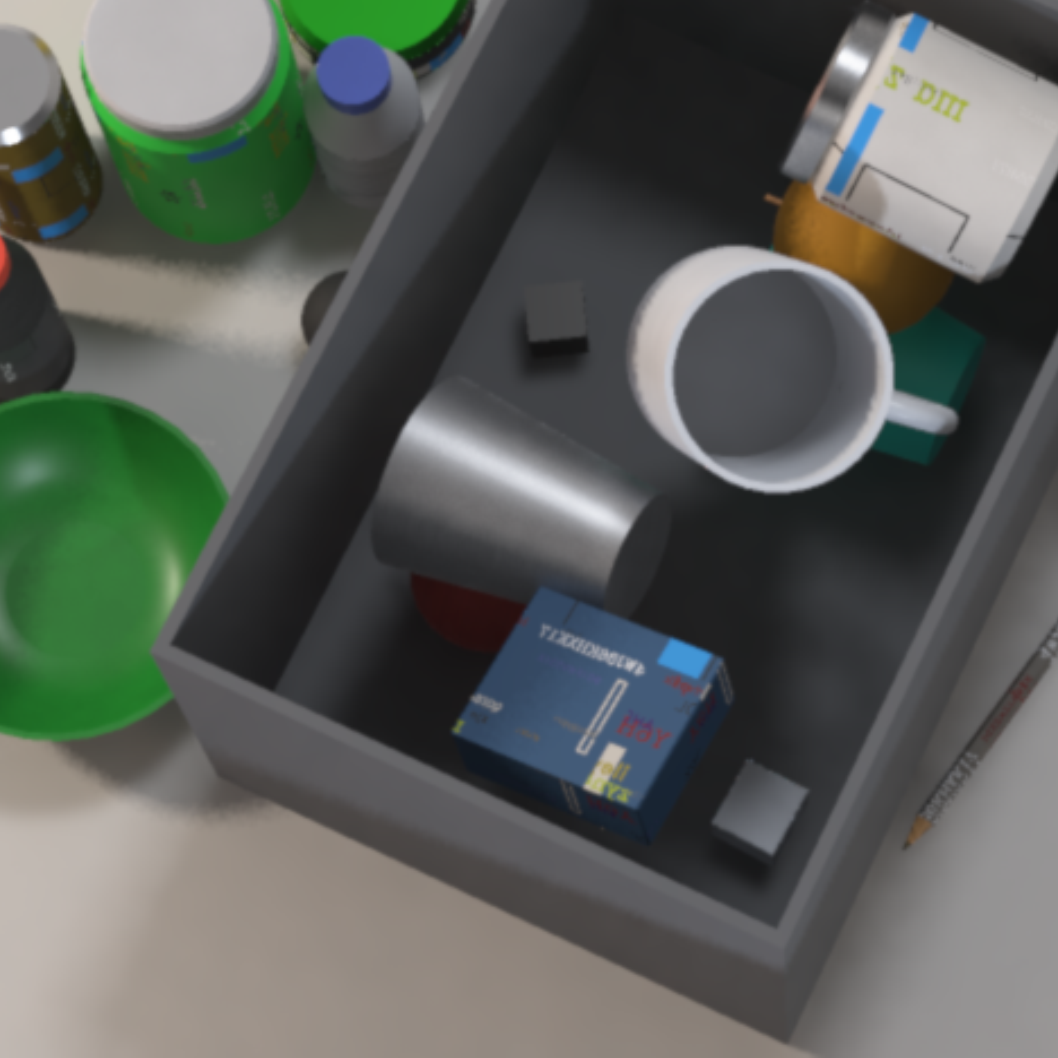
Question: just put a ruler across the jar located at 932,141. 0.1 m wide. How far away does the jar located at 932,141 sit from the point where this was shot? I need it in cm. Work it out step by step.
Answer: Physical size = 10.0 cm, as given
Edges: (819, 84), (1043, 196)
Apparent size = sqrt((1043 - 819)**2 + (196 - 84)**2) = 250 px
Focal length ~ 4910 px
Distance from the camera = focal length * physical size / apparent size = 4910 * 10.0 / 250 = 196.4 cm
